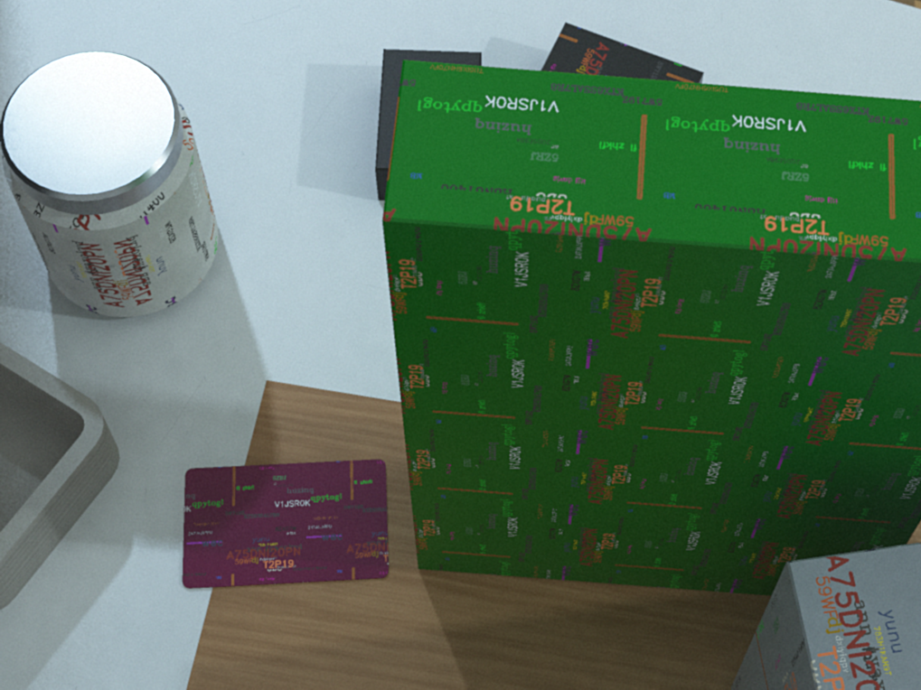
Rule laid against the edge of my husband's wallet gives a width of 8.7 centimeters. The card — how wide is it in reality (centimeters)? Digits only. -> 5.3
